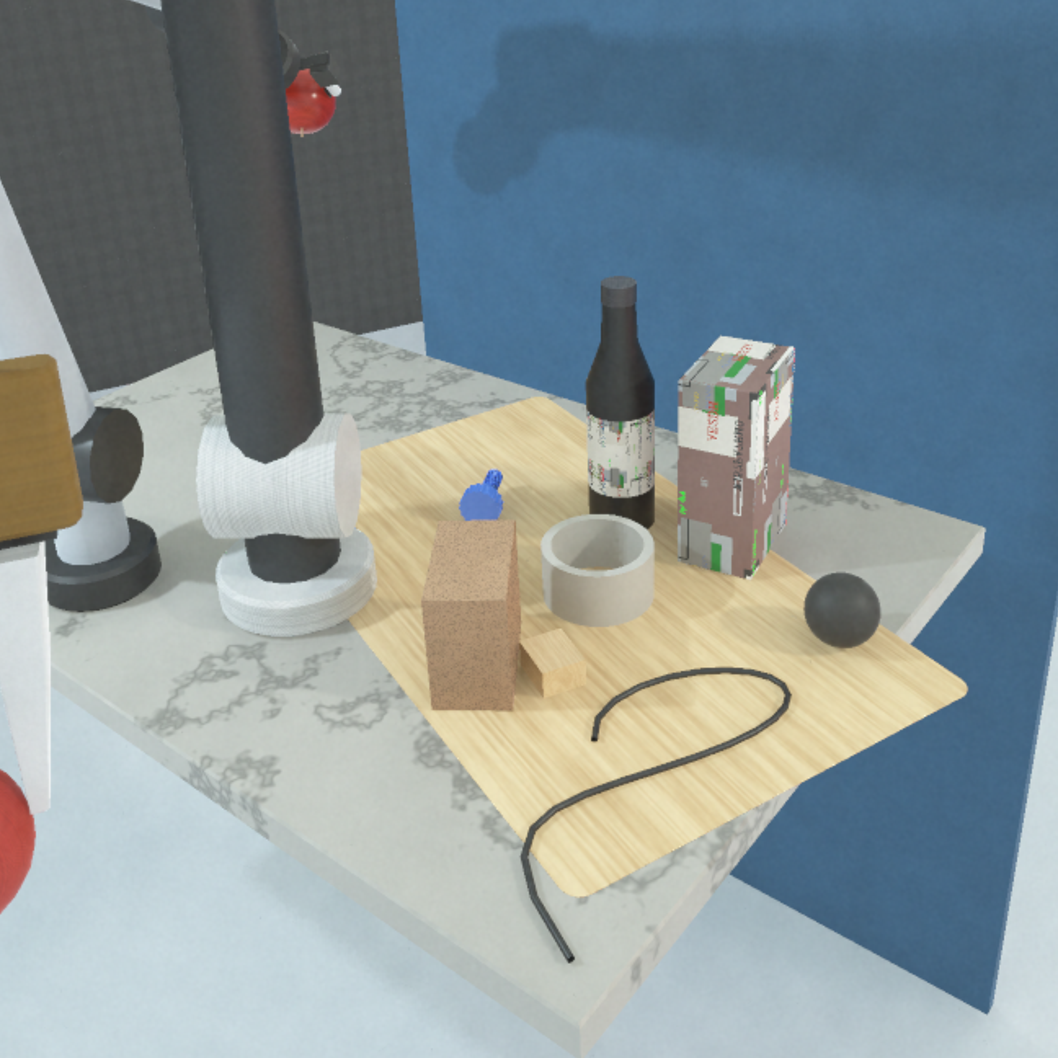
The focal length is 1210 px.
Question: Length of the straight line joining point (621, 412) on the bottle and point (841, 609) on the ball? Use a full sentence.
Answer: The segment joining point (621, 412) on the bottle and point (841, 609) on the ball has a length of 24.6 cm.

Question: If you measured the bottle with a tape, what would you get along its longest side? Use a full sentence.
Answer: The longest visible dimension of the bottle is 21.6 cm.

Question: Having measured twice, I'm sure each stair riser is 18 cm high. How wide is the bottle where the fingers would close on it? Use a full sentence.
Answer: In reality, the bottle is 5.7 cm wide.

